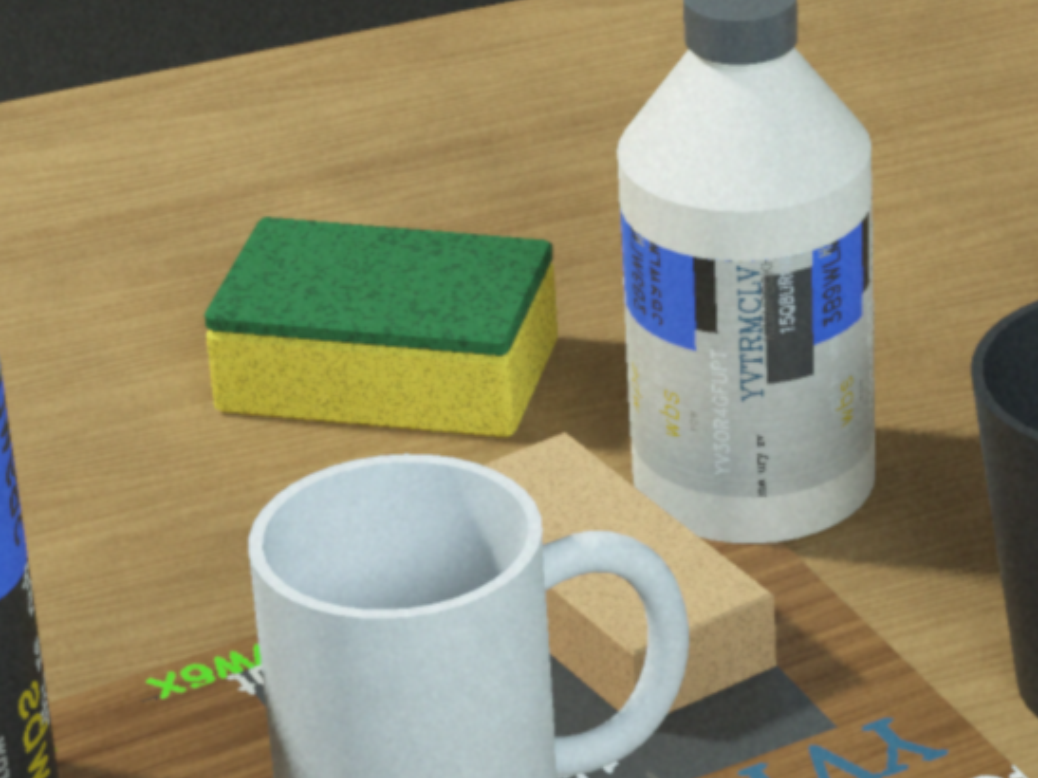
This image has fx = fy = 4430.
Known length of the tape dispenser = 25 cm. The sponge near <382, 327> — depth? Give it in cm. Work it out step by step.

Actual size ≈ 10.1 cm
Edge pixels: (205, 312), (555, 341)
Apparent size = √((555 − 205)² + (341 − 312)²) = 351 px
Distance = focal length × actual size ÷ apparent size = 4430 × 10.1 ÷ 351 = 127.5 cm
